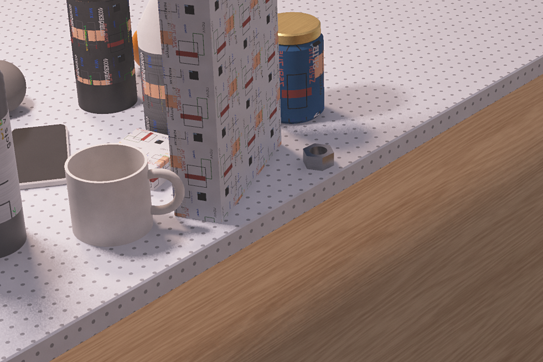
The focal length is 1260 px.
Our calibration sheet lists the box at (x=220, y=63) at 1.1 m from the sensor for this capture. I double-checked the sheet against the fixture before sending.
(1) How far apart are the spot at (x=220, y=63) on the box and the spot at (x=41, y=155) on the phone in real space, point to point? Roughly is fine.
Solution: 0.3 m
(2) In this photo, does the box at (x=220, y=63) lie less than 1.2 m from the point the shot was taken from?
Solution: yes
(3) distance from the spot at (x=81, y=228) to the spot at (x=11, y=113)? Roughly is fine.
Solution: 0.3 m
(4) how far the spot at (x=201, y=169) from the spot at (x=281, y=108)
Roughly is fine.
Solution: 0.2 m
